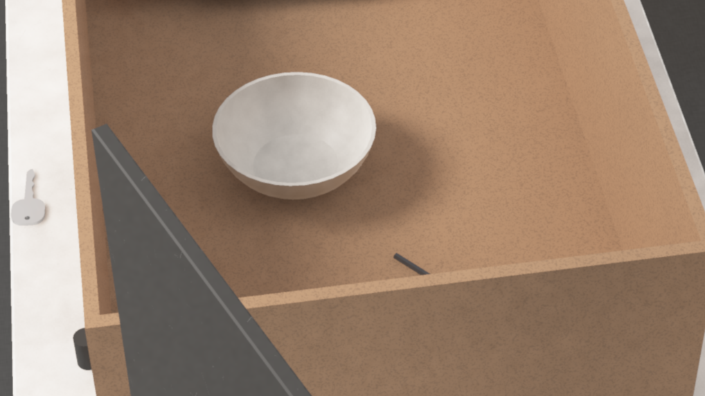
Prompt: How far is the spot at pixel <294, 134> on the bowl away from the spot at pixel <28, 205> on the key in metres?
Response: Approx. 0.21 m

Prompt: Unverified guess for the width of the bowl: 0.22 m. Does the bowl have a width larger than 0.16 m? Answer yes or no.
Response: No

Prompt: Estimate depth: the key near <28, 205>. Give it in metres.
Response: Approx. 1.48 m

